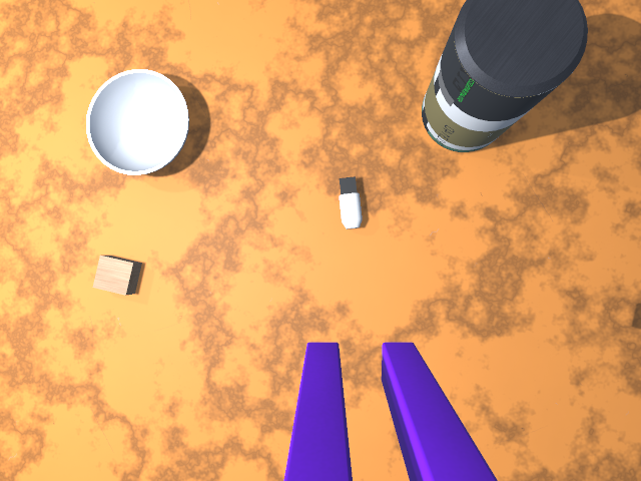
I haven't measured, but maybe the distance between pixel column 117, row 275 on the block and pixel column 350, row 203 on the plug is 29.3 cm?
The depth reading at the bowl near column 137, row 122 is 35.2 cm.
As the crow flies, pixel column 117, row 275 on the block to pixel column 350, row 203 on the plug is 19.6 cm.
